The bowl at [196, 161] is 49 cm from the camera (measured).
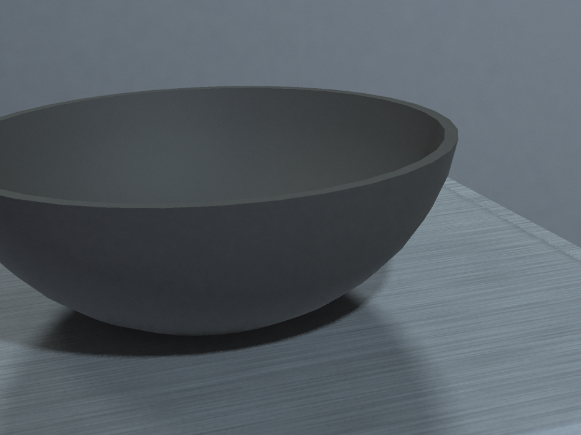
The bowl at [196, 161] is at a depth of 49 cm.
